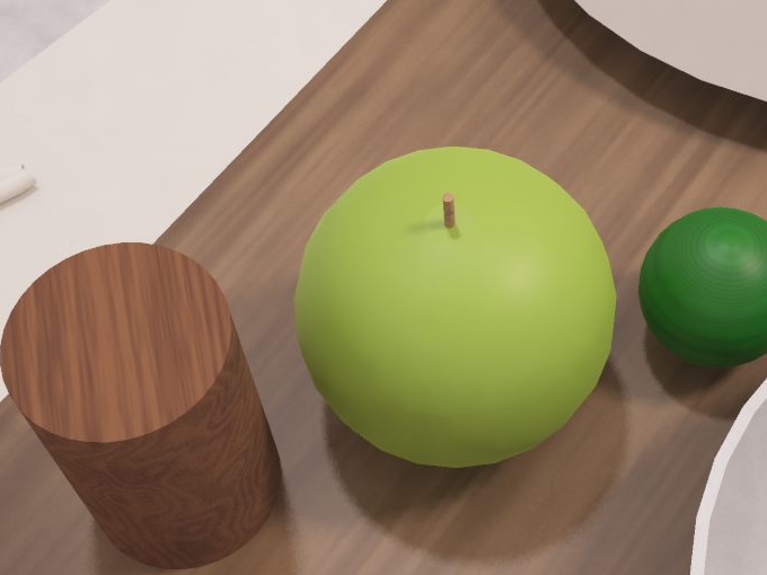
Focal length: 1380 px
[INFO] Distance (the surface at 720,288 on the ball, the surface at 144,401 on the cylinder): 14.5cm
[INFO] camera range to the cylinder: 29.3cm
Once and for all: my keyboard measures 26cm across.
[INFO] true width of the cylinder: 5cm
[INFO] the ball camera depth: 34.6cm
